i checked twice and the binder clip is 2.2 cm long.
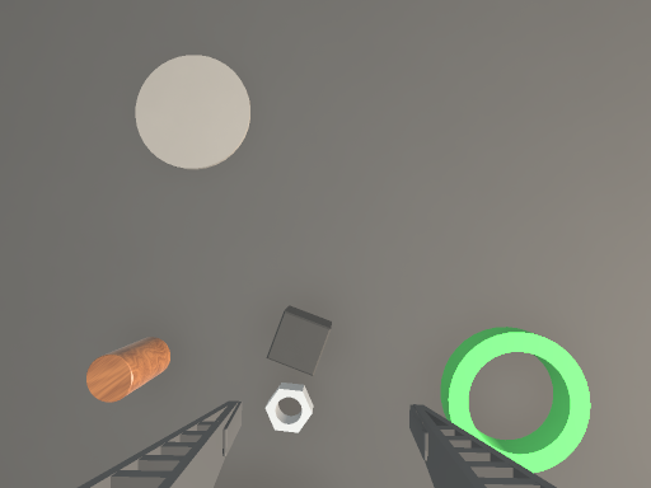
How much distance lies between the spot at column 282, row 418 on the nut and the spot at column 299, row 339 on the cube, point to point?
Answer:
7.4 cm.
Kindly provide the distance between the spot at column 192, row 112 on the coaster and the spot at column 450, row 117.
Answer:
21.6 cm.
